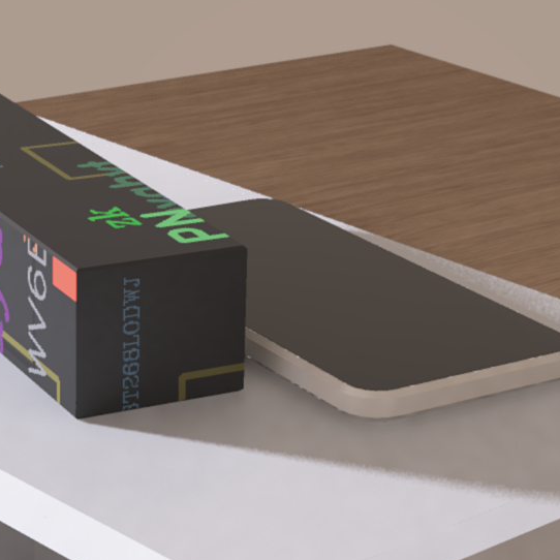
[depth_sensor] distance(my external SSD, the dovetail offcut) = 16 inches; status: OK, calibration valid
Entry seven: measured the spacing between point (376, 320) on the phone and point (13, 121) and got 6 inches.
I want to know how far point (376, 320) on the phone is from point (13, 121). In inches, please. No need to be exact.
6 inches.
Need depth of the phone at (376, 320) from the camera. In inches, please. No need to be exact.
28 inches.
